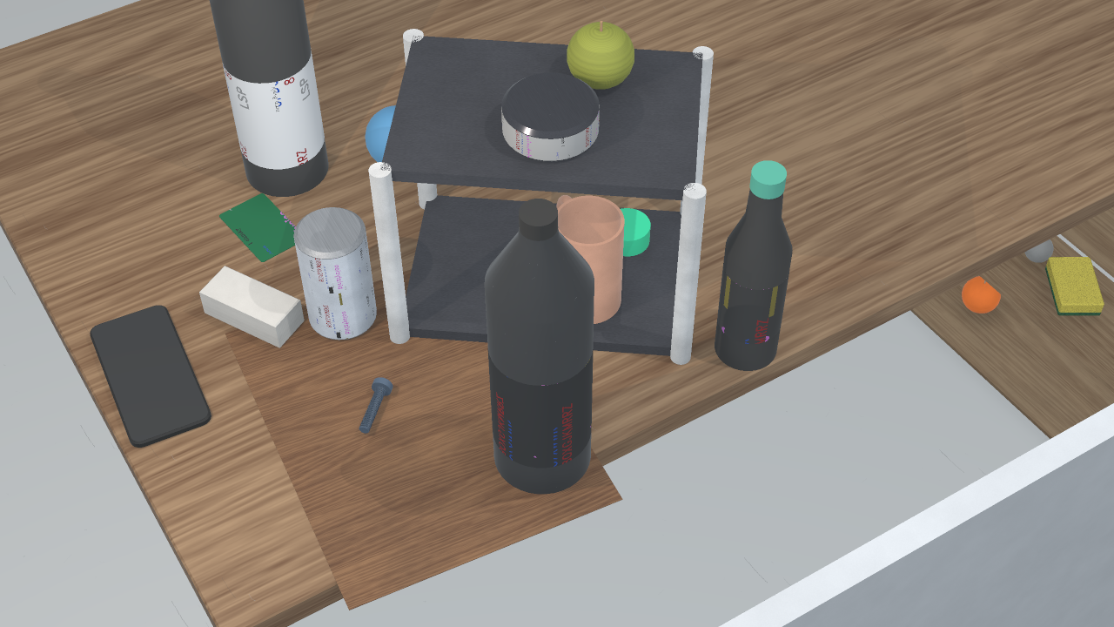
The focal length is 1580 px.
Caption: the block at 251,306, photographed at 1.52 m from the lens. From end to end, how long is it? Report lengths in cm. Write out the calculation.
Depth = 152.0 cm (as stated)
Opposite edges: (206, 285), (297, 327)
Size in pixels = √((297 − 206)² + (327 − 285)²) = 100 px
Real size = depth × size in pixels / focal length = 152.0 × 100 / 1580 = 9.6 cm
